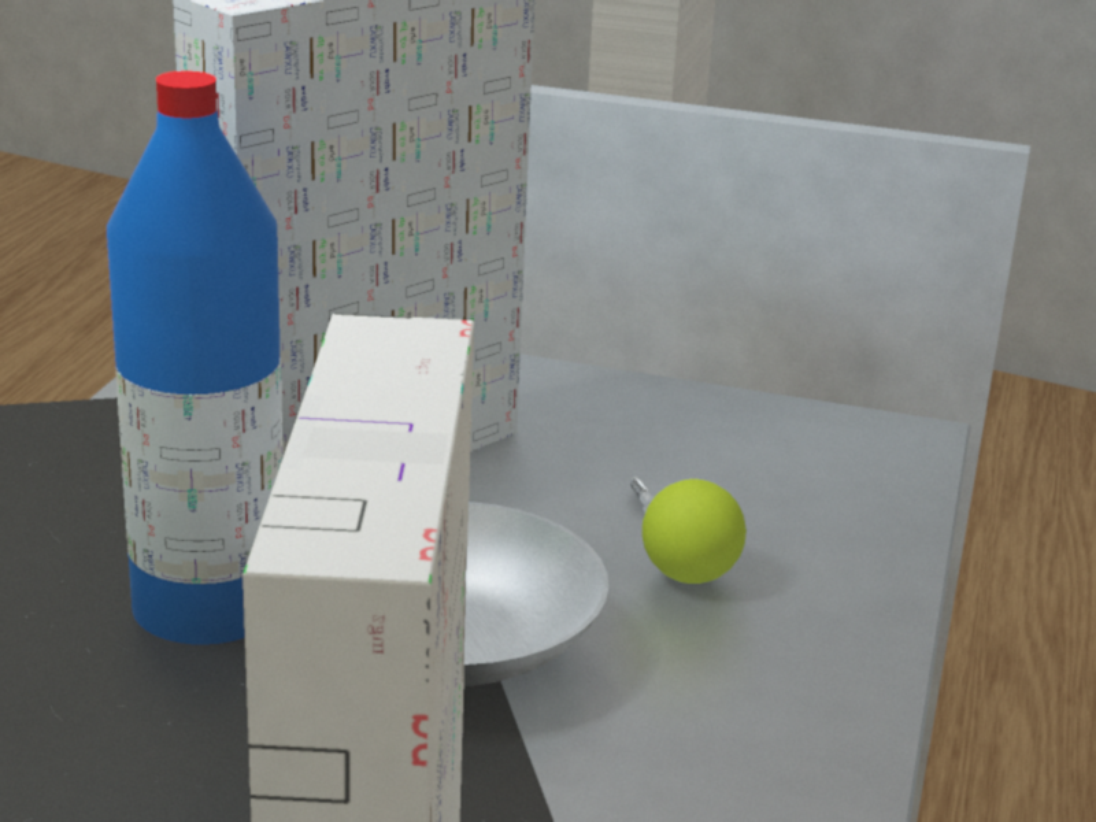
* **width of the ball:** 6.1 centimeters.
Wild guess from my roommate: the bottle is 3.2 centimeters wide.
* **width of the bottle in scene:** 8.6 centimeters.
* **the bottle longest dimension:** 31.6 centimeters.
